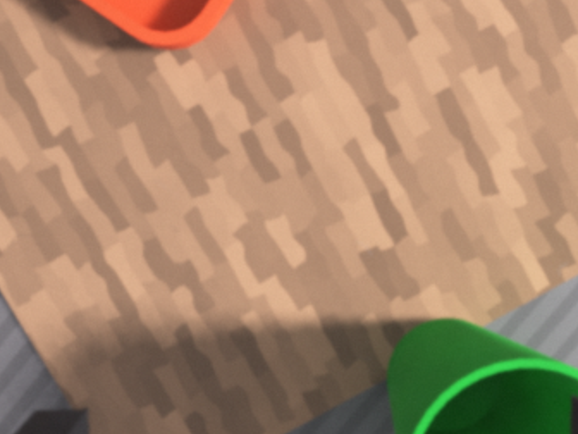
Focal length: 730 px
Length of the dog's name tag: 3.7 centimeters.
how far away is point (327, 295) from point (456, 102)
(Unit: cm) Roughly 11.1 centimeters
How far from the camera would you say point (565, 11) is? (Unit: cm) Roughly 34.3 centimeters
